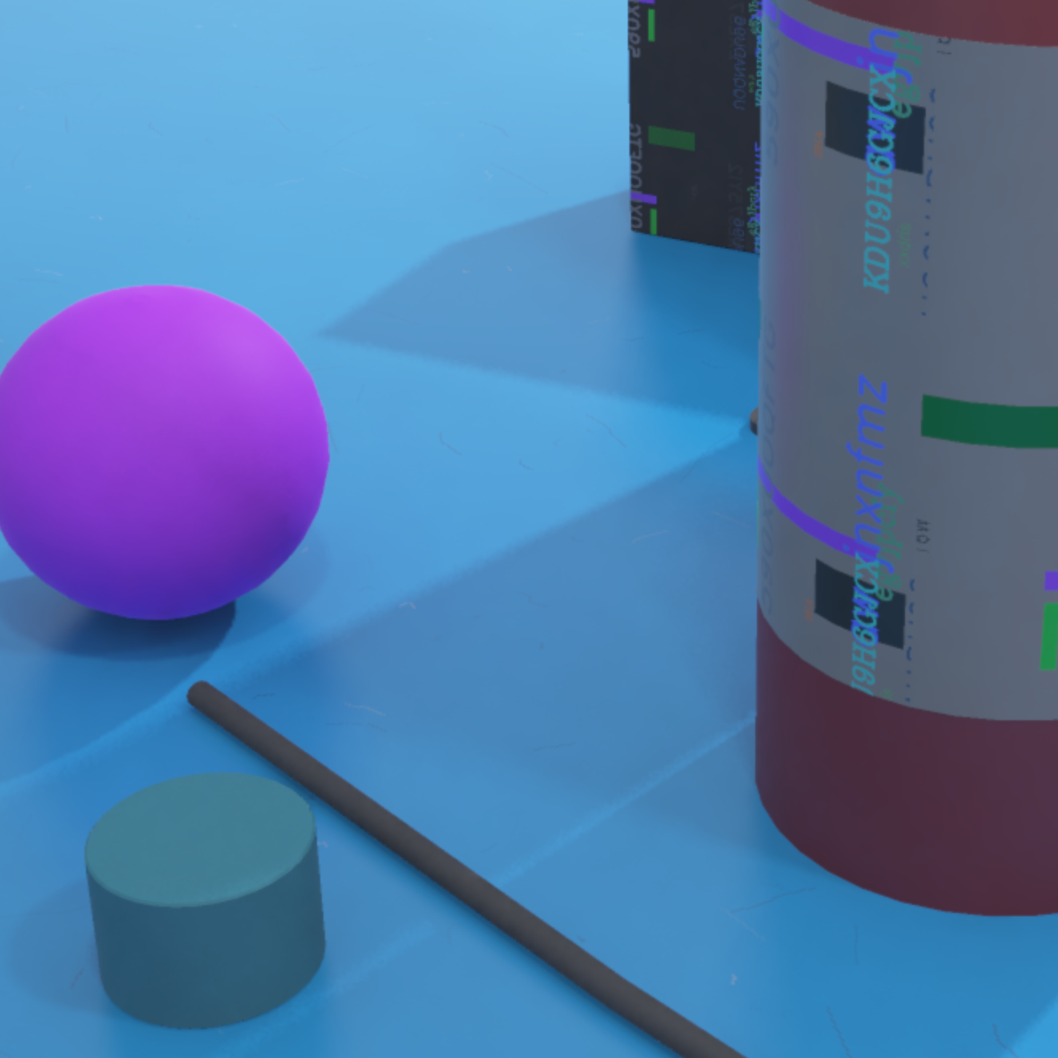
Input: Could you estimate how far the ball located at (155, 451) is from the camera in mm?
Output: ~462 mm
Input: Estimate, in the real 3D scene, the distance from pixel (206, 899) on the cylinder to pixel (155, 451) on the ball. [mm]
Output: ~110 mm
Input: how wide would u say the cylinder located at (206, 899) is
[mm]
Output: ~35 mm
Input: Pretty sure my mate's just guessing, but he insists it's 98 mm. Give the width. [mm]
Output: ~35 mm
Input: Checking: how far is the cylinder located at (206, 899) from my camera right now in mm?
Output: ~381 mm
